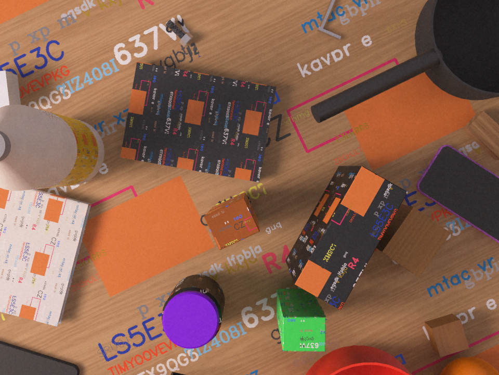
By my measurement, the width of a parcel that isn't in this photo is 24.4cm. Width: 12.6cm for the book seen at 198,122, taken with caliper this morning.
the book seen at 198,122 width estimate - 12.6cm
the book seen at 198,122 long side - 18.4cm
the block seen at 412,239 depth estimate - 89.5cm
